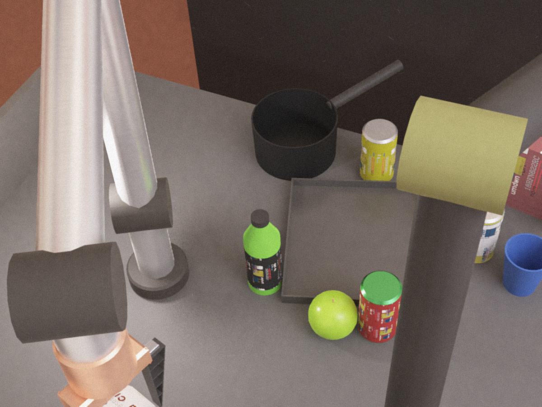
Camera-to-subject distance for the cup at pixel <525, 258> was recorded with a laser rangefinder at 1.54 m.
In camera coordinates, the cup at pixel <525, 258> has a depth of 1.54 m.
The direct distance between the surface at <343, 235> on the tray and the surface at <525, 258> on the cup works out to 0.35 m.
